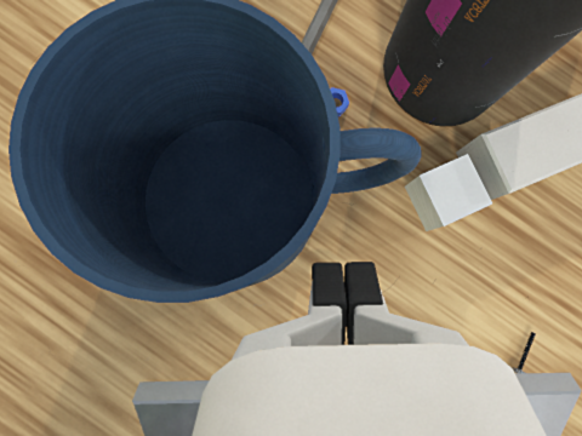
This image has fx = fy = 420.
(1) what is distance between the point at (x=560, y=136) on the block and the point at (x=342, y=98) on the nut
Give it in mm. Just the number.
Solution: 109
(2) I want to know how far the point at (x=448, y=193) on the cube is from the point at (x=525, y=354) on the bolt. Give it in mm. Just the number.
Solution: 95
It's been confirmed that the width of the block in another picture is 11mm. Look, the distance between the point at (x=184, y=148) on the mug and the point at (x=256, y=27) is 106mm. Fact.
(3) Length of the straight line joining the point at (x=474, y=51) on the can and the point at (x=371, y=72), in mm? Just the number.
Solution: 85
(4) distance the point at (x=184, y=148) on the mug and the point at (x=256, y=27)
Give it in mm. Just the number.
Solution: 106
